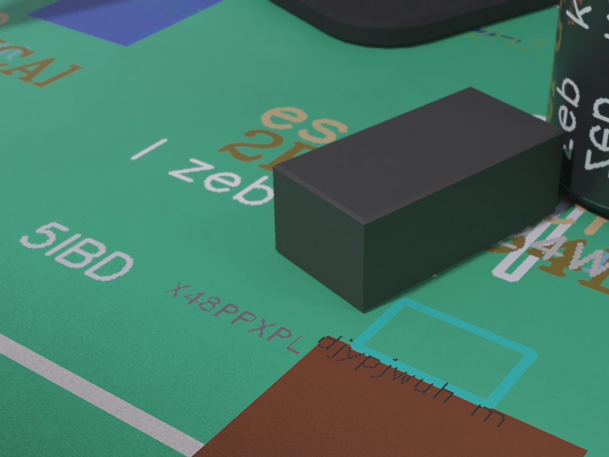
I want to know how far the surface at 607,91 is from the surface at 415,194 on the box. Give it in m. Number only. 0.057
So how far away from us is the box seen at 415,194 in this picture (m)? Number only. 0.247
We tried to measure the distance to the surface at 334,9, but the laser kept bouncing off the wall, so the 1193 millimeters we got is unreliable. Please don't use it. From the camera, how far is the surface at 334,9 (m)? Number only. 0.381
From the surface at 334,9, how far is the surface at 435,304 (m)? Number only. 0.159
